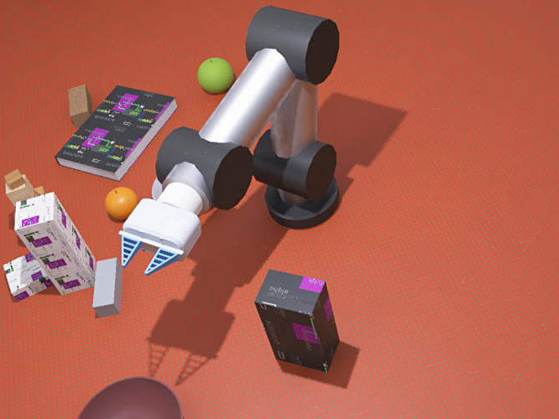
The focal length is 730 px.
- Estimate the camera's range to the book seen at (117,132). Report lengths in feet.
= 5.3
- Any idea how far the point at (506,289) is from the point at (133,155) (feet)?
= 2.7
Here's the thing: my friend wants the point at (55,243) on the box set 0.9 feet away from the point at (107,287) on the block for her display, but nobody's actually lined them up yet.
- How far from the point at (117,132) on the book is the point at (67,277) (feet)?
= 1.3
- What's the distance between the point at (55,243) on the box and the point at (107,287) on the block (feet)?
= 0.4
